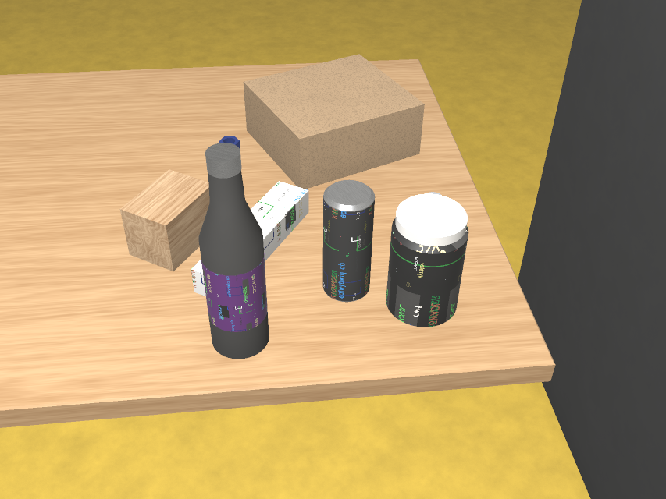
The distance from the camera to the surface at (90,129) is 1118 millimeters.
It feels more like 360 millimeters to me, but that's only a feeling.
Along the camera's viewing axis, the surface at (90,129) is 1118 millimeters out.
